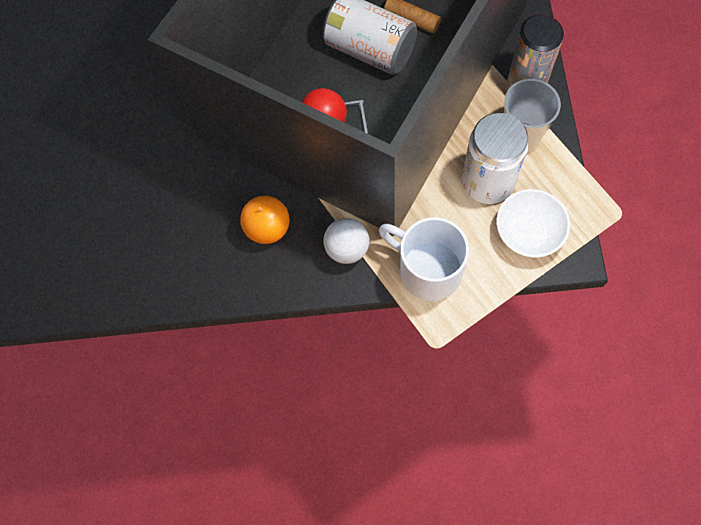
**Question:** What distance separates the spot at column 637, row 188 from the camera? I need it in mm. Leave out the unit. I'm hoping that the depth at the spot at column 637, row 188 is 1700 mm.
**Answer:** 1706

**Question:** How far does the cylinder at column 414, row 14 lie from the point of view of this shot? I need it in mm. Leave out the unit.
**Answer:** 1038

